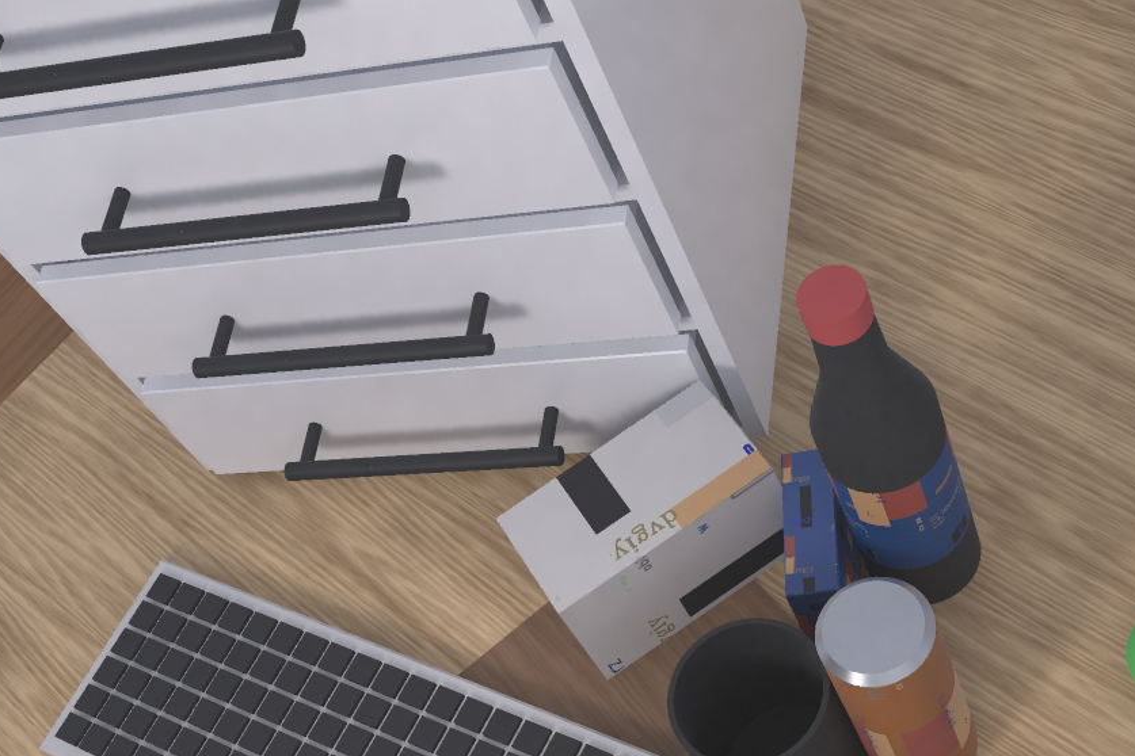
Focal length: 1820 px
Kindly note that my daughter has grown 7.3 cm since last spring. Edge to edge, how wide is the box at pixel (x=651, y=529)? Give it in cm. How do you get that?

Distance ≈ 90.8 cm
Endpoints: (550, 599), (761, 454)
Size in the image = sqrt((761 - 550)^2 + (599 - 454)^2) = 256 px
True size = distance * size in the image / focal length = 90.8 * 256 / 1820 = 12.8 cm
